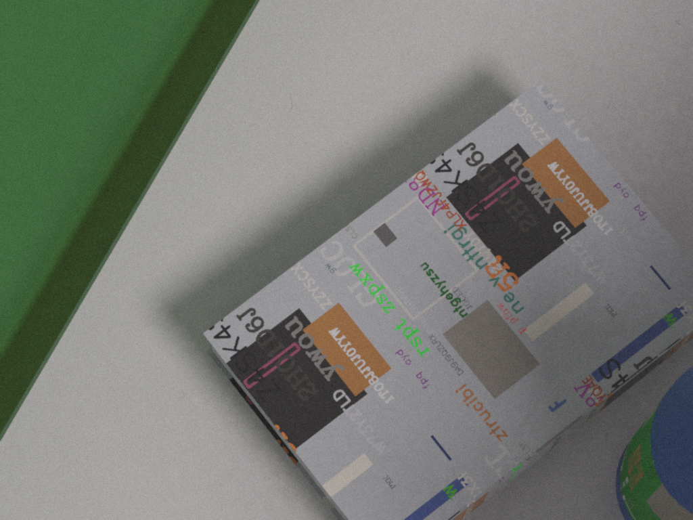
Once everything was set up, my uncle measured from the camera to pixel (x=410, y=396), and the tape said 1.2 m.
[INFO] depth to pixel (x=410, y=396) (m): 1.2
